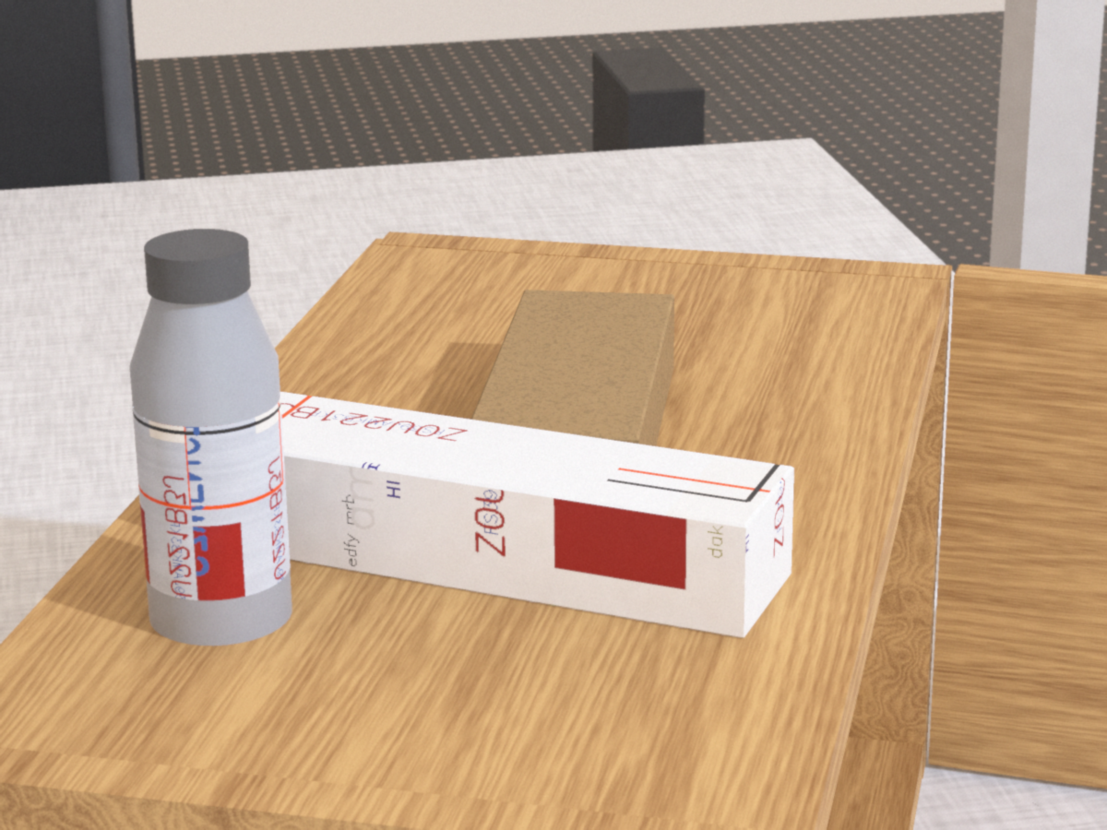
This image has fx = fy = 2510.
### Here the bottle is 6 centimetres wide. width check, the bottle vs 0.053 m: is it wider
yes

